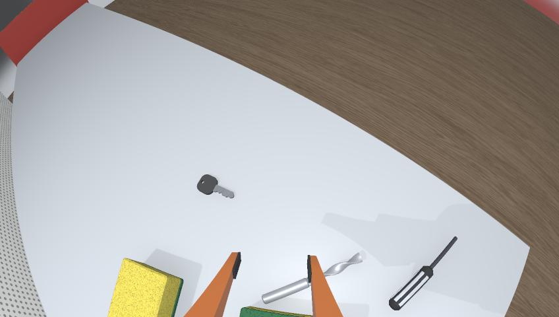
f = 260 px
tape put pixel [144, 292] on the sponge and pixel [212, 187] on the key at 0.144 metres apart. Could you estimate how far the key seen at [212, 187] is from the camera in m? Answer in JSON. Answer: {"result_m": 0.297}
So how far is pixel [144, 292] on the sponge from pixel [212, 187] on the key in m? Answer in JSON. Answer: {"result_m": 0.144}
